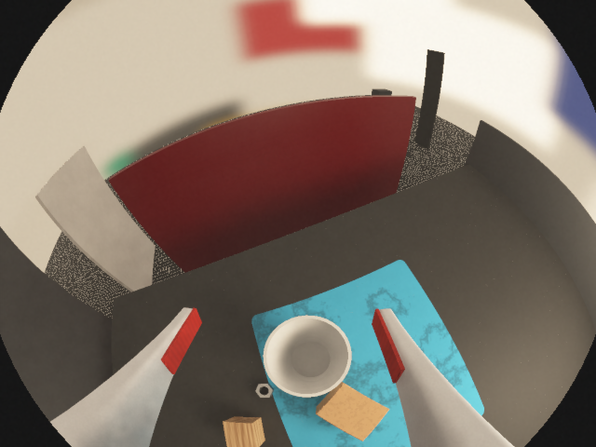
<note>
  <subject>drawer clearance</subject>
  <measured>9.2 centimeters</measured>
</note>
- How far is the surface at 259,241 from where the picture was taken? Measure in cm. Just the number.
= 79.7
